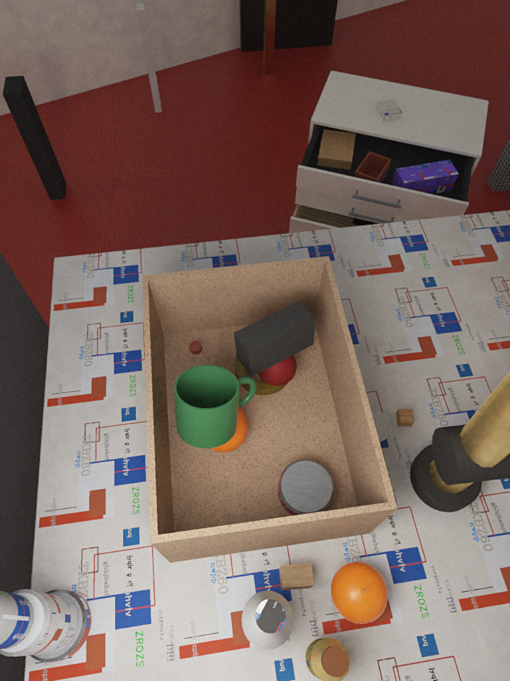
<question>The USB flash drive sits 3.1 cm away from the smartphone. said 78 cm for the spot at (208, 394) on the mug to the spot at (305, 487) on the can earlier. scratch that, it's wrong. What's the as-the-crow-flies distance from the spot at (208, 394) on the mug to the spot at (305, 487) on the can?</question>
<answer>About 20.2 cm</answer>
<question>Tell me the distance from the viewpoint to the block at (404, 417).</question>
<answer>About 83.7 cm</answer>
